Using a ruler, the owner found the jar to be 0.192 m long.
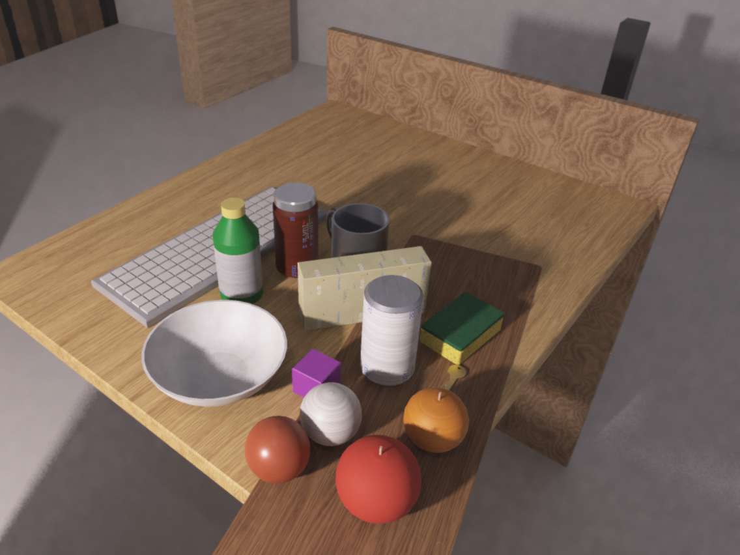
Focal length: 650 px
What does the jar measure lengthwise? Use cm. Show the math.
True span = 19.2 cm (given)
No estimate is needed, so the answer is 19.2 cm.
